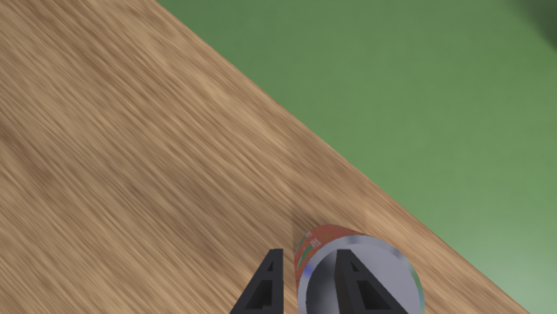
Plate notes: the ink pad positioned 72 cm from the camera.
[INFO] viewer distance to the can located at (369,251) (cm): 16.2
